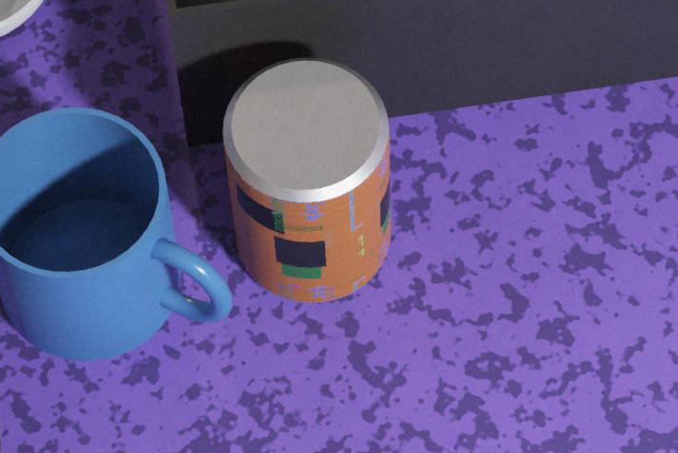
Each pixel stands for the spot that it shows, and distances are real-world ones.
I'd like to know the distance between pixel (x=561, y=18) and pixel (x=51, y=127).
0.8 ft
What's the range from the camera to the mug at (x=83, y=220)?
4.3 ft
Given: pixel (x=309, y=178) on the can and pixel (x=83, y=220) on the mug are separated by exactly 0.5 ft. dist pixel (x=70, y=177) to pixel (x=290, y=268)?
0.4 ft
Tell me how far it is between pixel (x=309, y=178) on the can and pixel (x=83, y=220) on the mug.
0.5 ft
